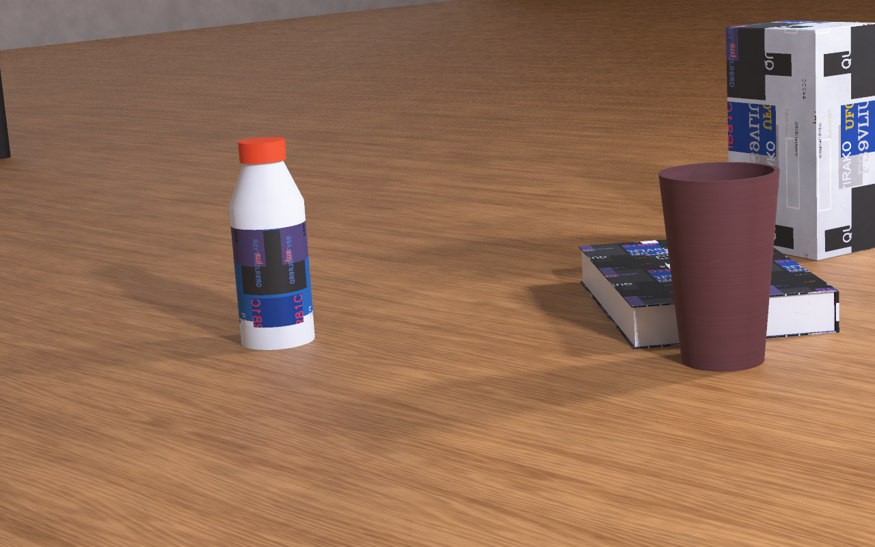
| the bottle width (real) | 5 centimetres |
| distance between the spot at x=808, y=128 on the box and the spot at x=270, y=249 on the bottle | 42 centimetres |
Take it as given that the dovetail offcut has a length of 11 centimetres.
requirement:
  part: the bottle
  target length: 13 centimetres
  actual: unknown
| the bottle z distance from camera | 100 centimetres |
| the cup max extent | 13 centimetres |
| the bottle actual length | 14 centimetres |
